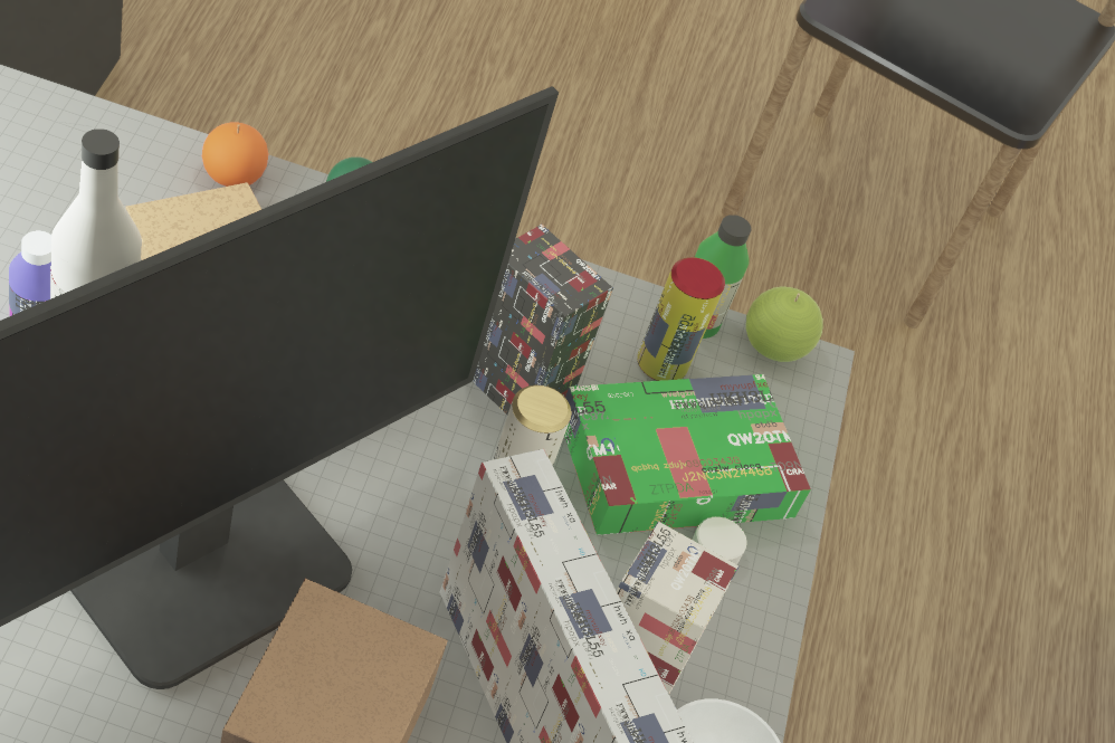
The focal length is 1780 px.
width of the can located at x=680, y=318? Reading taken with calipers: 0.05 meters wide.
0.05 meters
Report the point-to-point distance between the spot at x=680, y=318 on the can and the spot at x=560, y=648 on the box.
roughly 0.44 meters
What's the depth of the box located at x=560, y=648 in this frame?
roughly 1.29 meters
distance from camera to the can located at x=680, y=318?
roughly 1.63 meters
